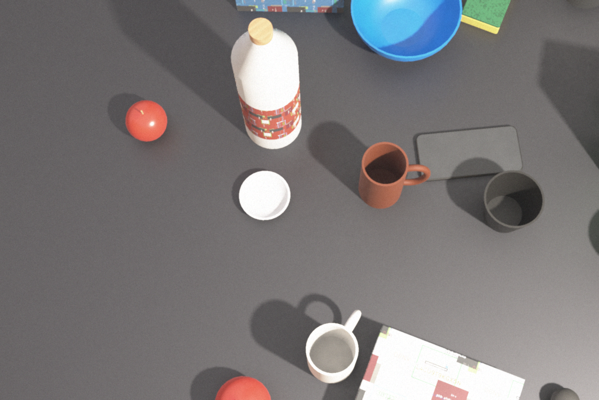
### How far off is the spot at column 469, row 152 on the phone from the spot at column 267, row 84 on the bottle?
About 37.5cm apart.

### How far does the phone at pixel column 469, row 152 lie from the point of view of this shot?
It's about 135cm away.

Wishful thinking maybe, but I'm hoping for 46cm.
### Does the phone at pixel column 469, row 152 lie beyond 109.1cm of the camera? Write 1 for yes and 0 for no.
1

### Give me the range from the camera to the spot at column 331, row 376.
I'd estimate 116.5cm.

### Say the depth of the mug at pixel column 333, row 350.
127.4cm or so.

